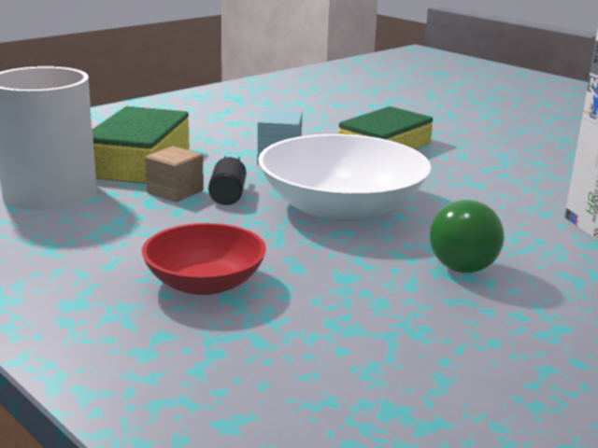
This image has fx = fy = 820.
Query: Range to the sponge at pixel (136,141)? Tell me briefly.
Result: Looks like 72.3 cm.
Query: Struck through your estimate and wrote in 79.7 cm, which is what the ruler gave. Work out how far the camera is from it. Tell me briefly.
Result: That's given as 79.7 cm.
